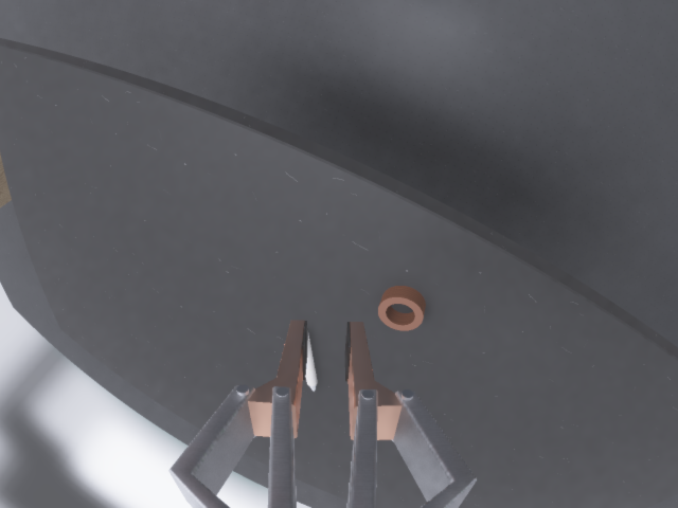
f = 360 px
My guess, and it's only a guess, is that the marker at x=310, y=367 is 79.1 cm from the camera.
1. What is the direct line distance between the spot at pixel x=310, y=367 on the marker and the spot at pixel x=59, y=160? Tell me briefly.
It comes to 52.6 cm.
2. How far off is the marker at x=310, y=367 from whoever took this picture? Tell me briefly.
About 50.2 cm from the camera.
